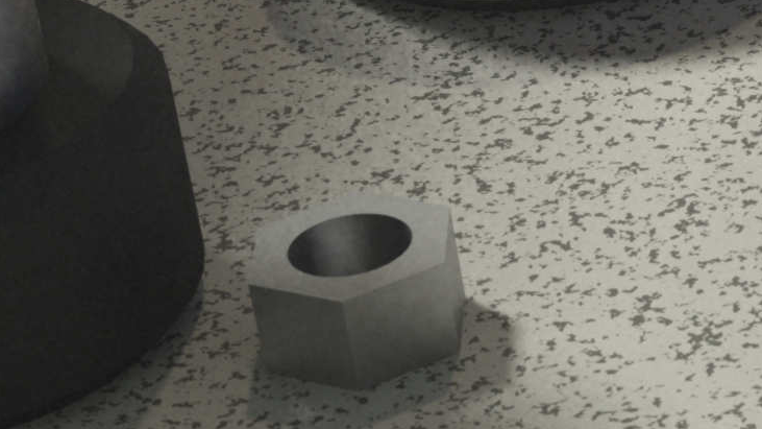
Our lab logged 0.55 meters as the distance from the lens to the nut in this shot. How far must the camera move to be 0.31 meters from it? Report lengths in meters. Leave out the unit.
0.24
